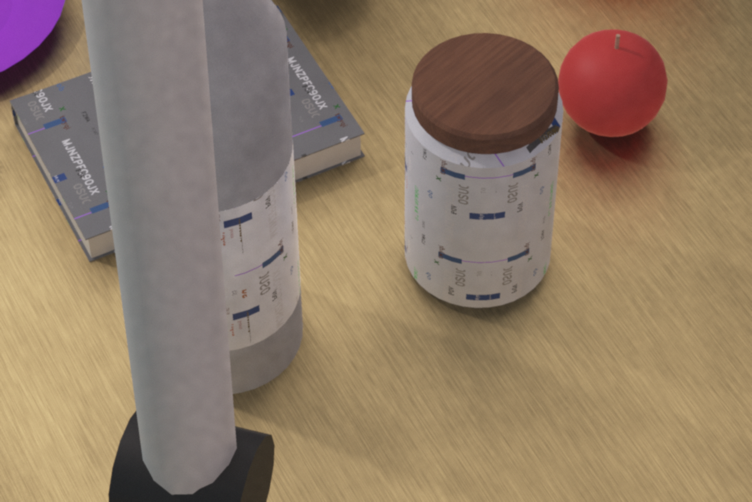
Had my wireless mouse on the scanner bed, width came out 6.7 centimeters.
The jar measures 8.2 centimeters across.
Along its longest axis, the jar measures 15.8 centimeters.
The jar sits 111.9 centimeters from the camera.
